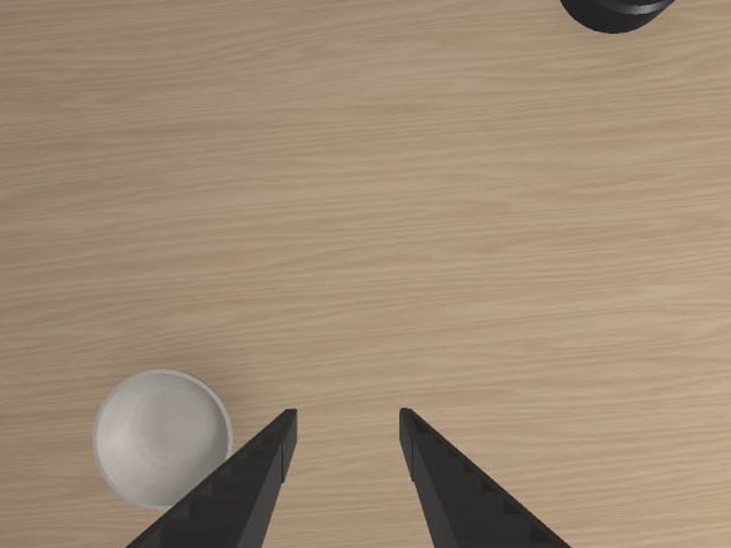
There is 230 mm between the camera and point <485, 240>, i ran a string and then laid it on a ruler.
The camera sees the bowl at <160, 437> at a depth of 219 mm.
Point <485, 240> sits 230 mm from the camera.
